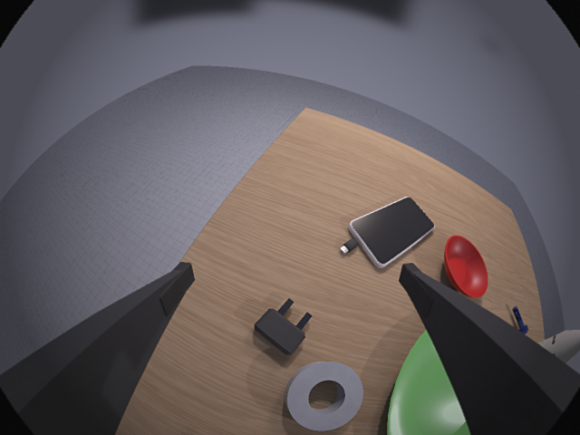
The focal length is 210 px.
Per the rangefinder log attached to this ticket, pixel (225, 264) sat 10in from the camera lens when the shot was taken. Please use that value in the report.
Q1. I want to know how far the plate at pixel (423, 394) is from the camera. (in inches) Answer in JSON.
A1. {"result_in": 6.3}

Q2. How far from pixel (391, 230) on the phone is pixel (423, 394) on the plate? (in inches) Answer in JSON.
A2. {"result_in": 10.2}

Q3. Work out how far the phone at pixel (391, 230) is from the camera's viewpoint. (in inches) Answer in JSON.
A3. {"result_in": 12.4}

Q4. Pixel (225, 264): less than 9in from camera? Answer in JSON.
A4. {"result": false}

